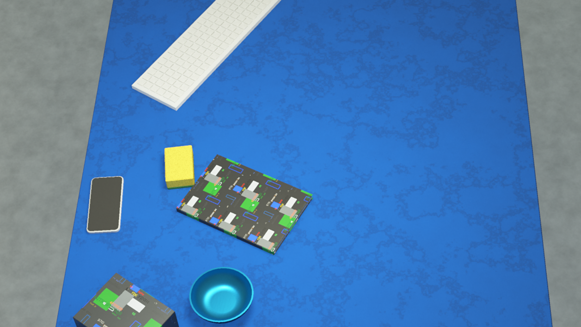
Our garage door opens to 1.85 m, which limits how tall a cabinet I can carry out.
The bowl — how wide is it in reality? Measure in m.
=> 0.13 m
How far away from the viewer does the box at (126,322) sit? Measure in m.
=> 2.29 m
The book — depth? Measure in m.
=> 2.5 m
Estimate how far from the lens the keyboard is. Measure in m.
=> 2.78 m
